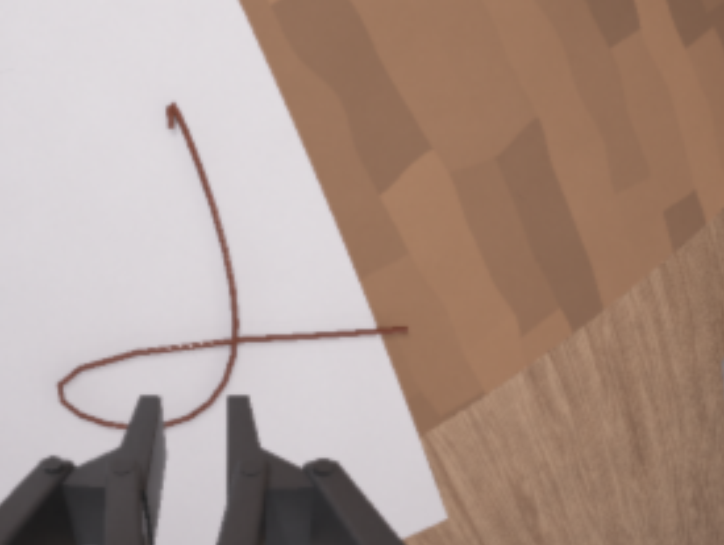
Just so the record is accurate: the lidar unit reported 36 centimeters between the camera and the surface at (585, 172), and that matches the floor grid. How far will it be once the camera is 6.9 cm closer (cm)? 29.1 cm.
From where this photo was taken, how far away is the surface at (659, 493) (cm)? About 156.7 cm.
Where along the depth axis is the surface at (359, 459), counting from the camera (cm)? About 37.8 cm.
